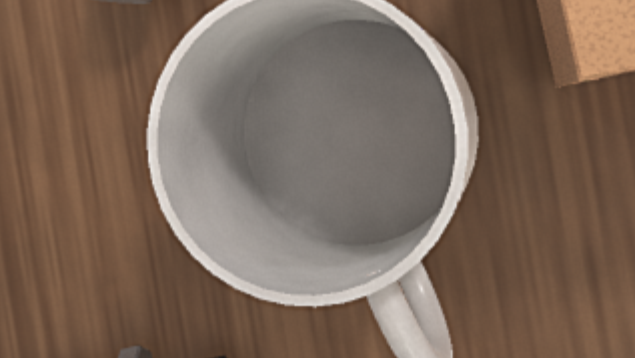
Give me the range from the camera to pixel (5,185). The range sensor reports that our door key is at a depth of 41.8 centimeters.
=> 35.1 centimeters
